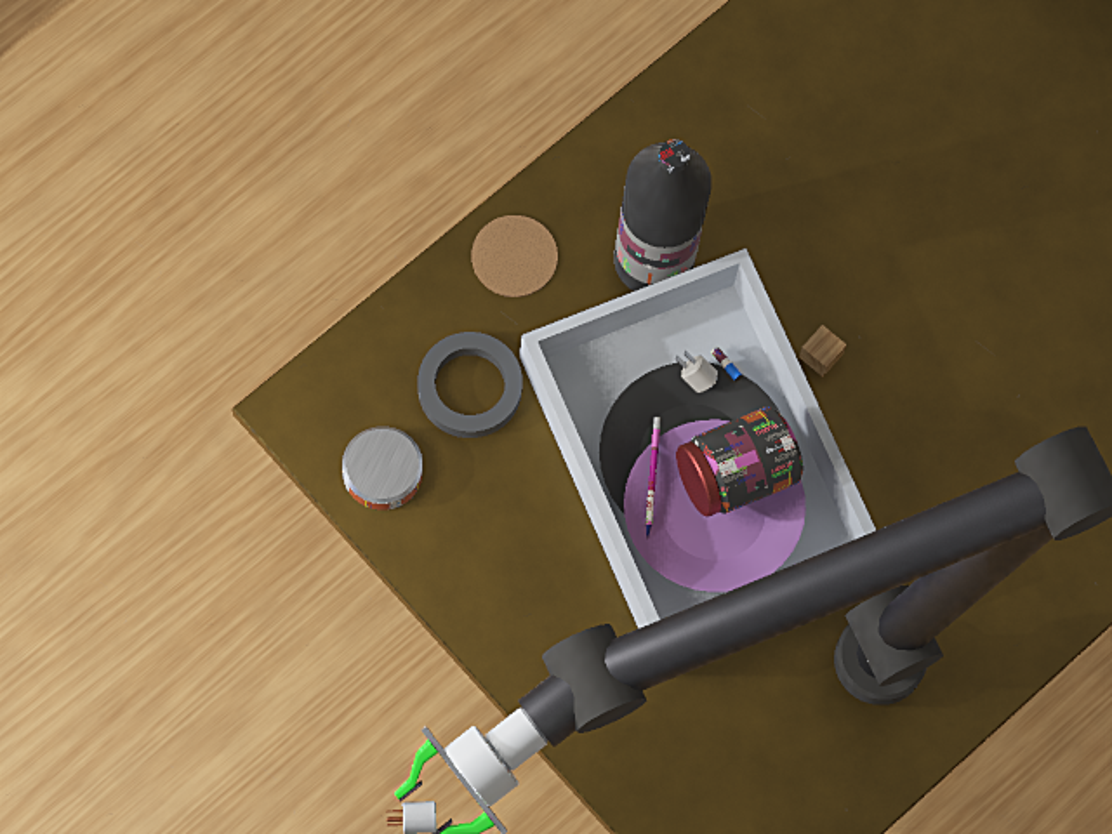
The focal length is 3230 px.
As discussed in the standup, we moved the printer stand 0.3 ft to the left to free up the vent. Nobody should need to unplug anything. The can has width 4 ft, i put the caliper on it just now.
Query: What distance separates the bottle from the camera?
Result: 10.8 ft.
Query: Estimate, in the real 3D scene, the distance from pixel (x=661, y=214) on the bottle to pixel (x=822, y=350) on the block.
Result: 0.9 ft.
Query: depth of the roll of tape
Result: 11.4 ft.
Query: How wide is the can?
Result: That 4 ft doesn't fit this picture. I'd estimate 0.3 ft.
